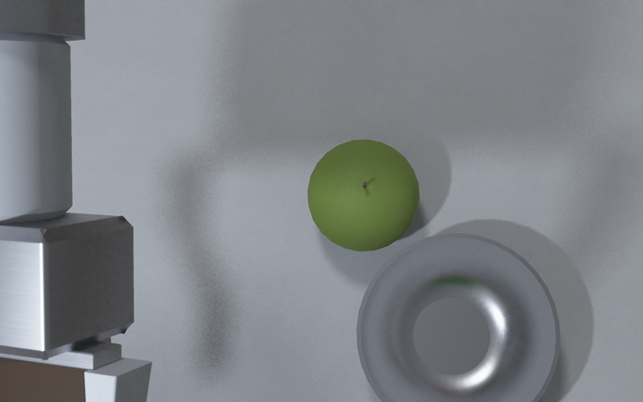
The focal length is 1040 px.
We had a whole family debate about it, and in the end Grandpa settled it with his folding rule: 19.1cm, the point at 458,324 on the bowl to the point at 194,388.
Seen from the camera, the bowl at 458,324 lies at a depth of 72.9cm.
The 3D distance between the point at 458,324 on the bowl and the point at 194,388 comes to 19.1cm.
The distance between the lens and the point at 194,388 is 72.9cm.
